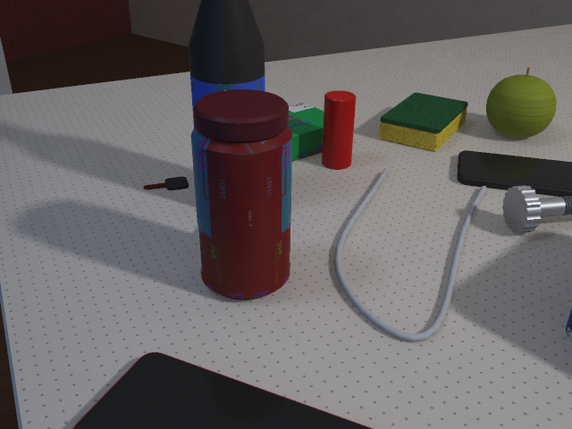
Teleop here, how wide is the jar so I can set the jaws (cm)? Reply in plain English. Edge to edge, the jar spans 6.1 centimetres.
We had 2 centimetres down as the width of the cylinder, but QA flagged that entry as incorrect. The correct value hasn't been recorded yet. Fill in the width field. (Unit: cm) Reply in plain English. Width-wise, the cylinder comes in at 2.9 centimetres.
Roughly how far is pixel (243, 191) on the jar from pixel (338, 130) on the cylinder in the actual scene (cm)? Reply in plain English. A straight line from pixel (243, 191) on the jar to pixel (338, 130) on the cylinder would be 23.4 centimetres long.
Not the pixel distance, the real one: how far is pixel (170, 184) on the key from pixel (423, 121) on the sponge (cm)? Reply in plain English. As the crow flies, pixel (170, 184) on the key to pixel (423, 121) on the sponge is 27.8 centimetres.
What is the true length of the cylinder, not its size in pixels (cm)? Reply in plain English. The span of the cylinder along its longest direction is 7.6 centimetres.
